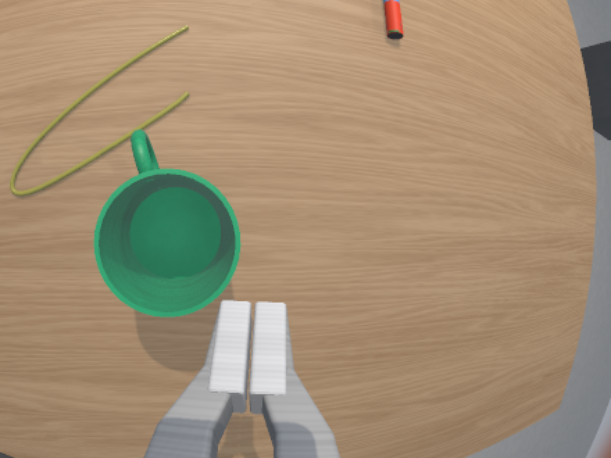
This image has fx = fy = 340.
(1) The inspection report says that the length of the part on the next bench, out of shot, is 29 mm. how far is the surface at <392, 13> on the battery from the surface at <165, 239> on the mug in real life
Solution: It comes to 330 mm.
